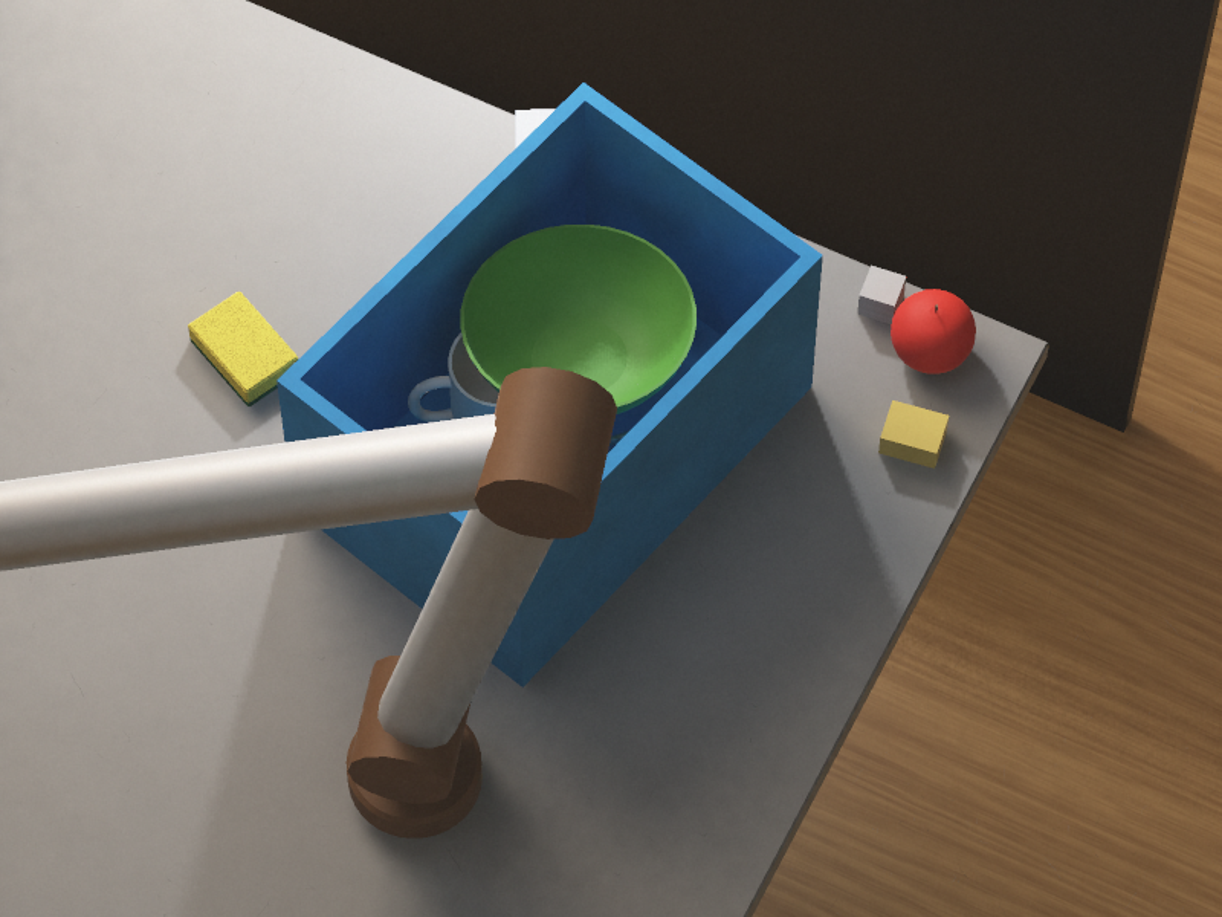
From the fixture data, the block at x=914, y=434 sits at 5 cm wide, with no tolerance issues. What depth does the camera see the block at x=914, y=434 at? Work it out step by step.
Physical size ≈ 5.0 cm (as stated)
Edges: (885, 426), (942, 442)
Size in pixels = √((942 - 885)² + (442 - 426)²) = 59 px
Focal length ≈ 4490 px
Distance = focal length × physical size / size in pixels = 4490 × 5.0 / 59 = 380.5 cm
